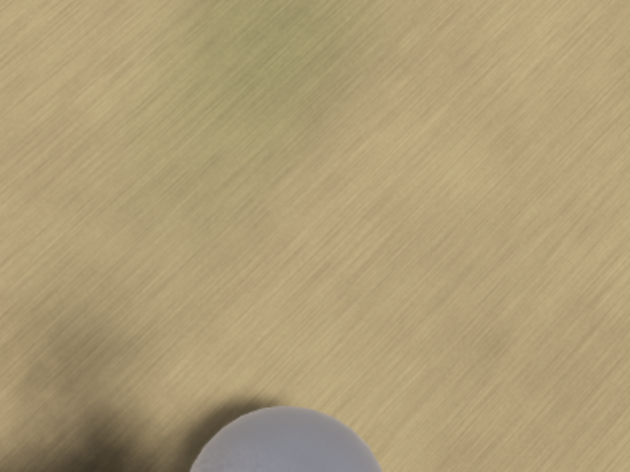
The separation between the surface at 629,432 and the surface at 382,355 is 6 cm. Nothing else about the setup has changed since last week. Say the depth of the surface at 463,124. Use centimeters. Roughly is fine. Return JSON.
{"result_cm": 23}
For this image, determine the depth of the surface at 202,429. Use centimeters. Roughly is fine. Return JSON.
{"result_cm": 21}
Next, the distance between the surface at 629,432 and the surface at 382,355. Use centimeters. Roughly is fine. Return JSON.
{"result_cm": 6}
